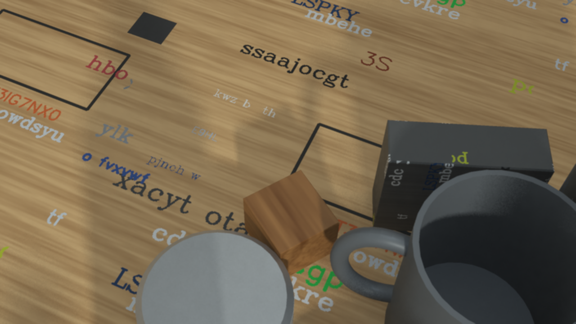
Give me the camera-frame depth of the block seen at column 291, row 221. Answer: 40.7 cm
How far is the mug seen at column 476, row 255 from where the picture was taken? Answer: 41.9 cm
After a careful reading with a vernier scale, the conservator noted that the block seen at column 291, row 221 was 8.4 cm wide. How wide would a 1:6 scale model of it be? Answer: 1.4 cm
